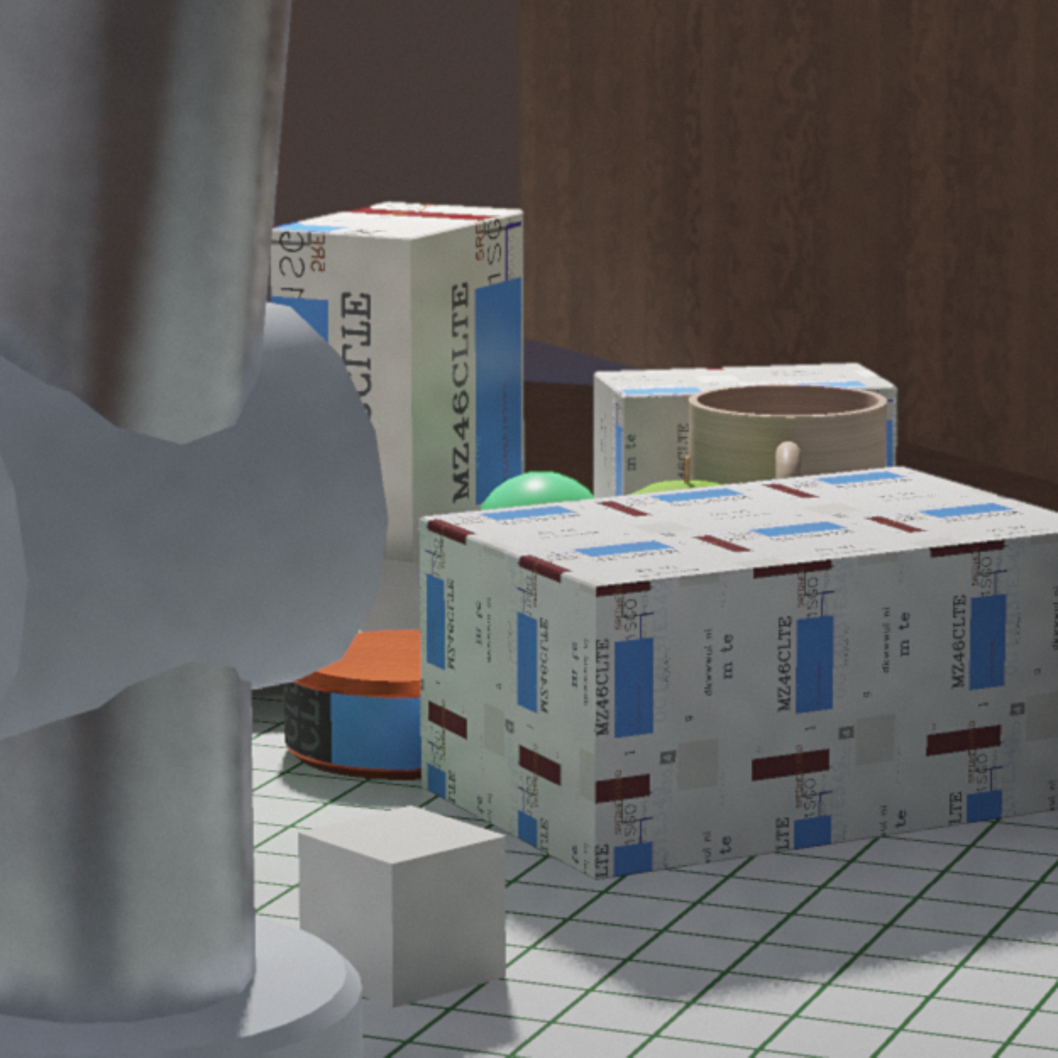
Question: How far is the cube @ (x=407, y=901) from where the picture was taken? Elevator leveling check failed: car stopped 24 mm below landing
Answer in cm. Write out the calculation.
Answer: Actual size ≈ 5.9 cm
Endpoints: (300, 906), (505, 906)
Size in the image = 505 − 300 = 205 px
Focal length ≈ 3920 px
Depth = focal length × actual size / size in the image = 3920 × 5.9 / 205 = 112.8 cm
